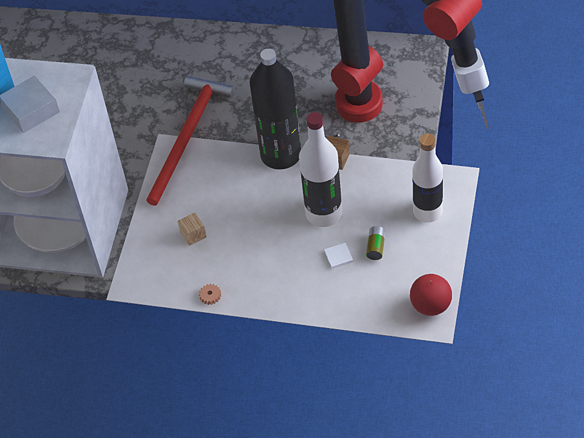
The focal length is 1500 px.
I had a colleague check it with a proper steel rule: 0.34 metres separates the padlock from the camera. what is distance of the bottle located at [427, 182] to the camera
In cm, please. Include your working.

Actual span ≈ 5.8 cm
Edges: (412, 177), (442, 177)
Span in pixels = 442 - 412 = 30 px
Depth = focal length · actual span / span in pixels = 1500 · 5.8 / 30 = 290.0 cm
